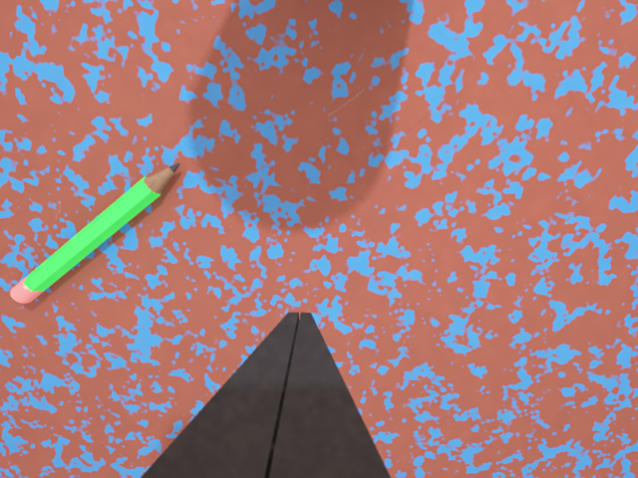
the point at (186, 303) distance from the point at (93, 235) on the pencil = 5.3 centimetres
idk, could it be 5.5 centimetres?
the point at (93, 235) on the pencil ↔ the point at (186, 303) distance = 5.3 centimetres
